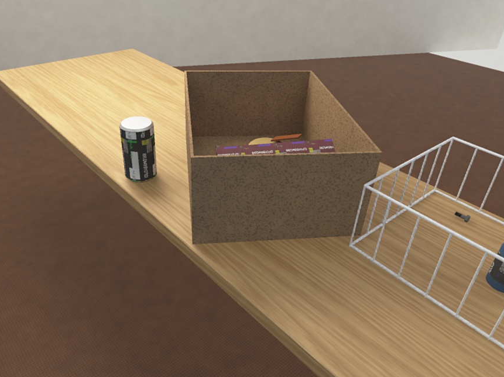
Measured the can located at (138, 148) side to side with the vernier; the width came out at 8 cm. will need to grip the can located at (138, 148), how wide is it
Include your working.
True span = 8.0 cm (as stated)
No estimate is needed, so the answer is 8.0 cm.
